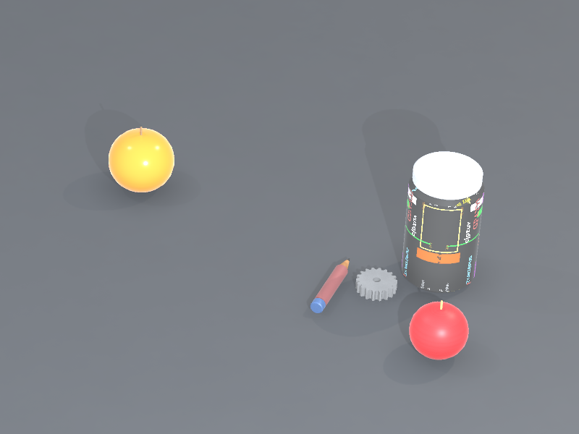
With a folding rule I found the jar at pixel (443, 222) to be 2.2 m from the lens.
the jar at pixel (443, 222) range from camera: 2.2 m.
